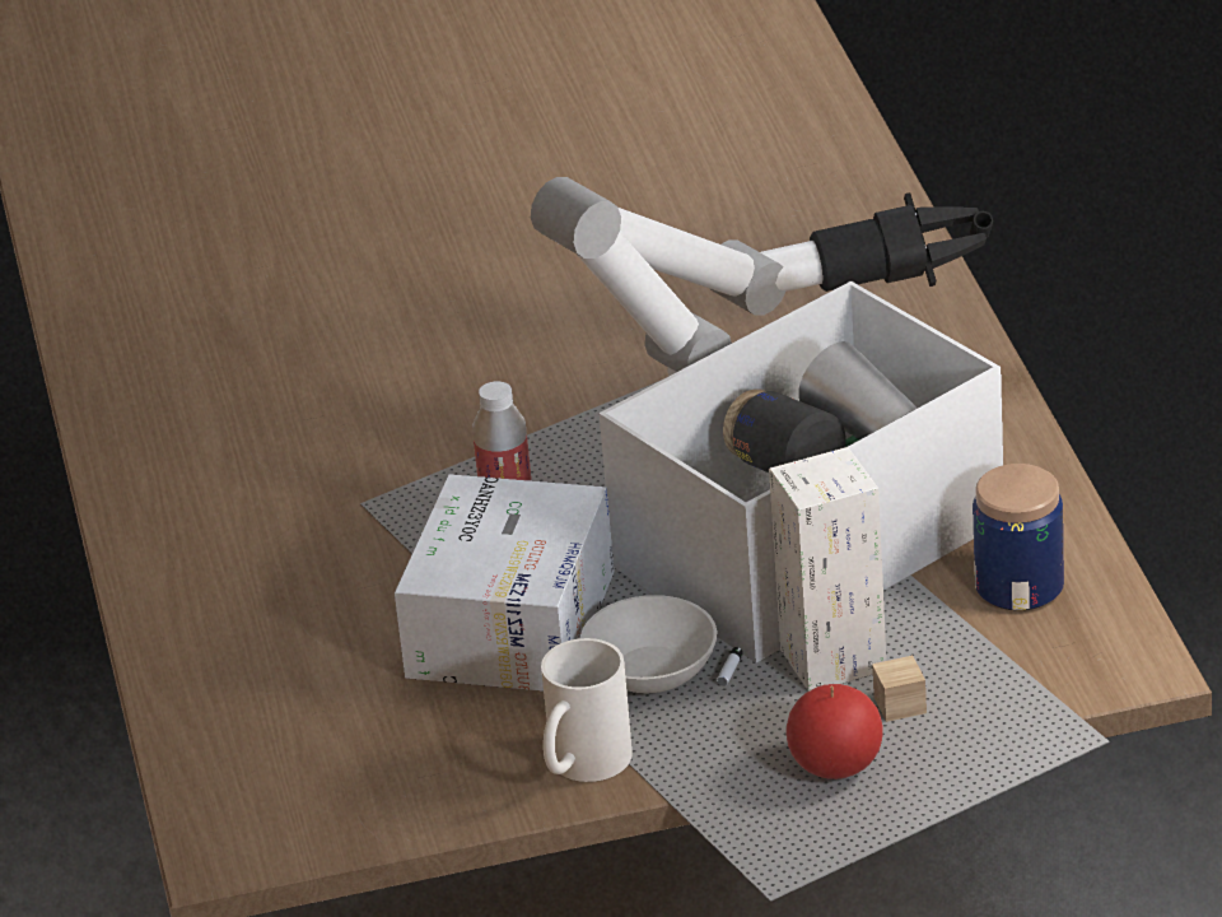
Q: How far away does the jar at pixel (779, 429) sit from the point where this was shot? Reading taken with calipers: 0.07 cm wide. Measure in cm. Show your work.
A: 0.07 cm can't be right, so I'll go by the picture.
True size ≈ 6.5 cm
Opposite edges: (770, 468), (797, 400)
Size in the image = √((797 − 770)² + (468 − 400)²) = 73 px
Focal length ≈ 4430 px
Depth = focal length × true size / size in the image = 4430 × 6.5 / 73 = 394.5 cm
